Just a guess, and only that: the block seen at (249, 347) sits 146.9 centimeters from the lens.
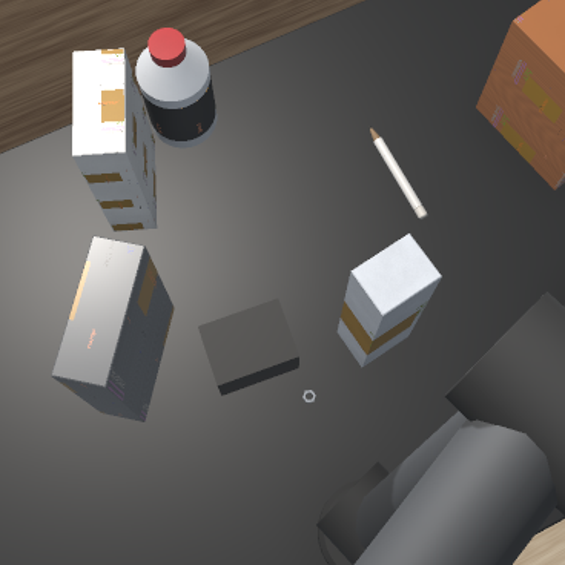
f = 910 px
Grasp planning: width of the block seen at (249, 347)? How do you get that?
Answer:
Distance from the camera ≈ 73.2 cm
Edges: (210, 361), (289, 332)
Apparent size = √((289 - 210)² + (361 - 332)²) = 84 px
Actual size = distance from the camera × apparent size / focal length = 73.2 × 84 / 910 = 6.8 cm
